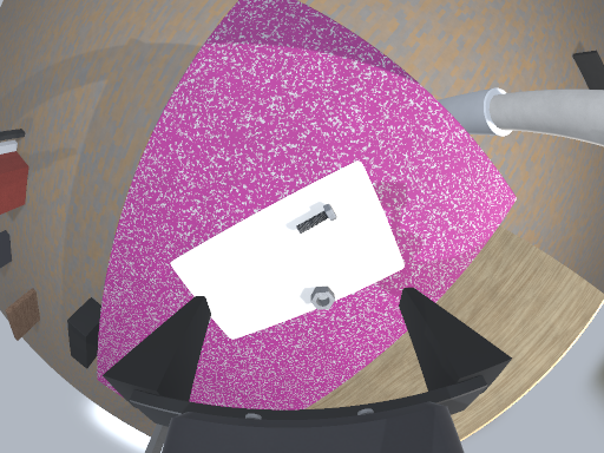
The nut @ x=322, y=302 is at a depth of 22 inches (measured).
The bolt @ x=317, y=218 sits 19 inches from the camera.
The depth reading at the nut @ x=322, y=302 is 22 inches.
